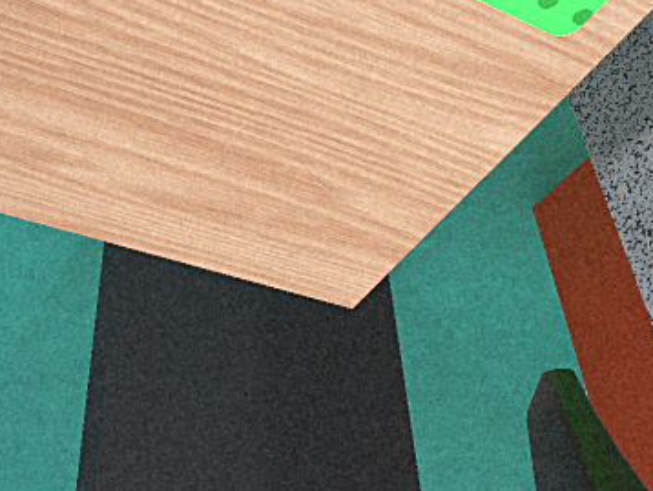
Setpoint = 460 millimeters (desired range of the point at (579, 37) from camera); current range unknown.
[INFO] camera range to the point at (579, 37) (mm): 349
